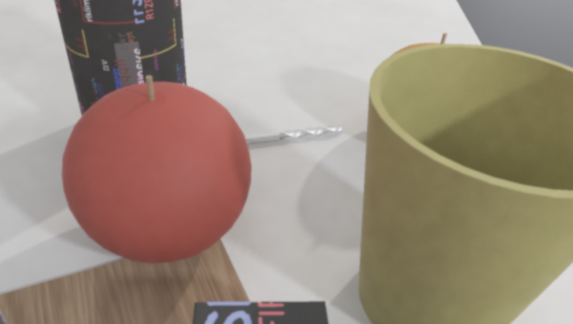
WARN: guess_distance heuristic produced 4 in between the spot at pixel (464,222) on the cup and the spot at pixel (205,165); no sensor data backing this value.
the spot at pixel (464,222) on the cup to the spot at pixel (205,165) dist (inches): 3.8
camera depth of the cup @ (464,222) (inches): 5.5
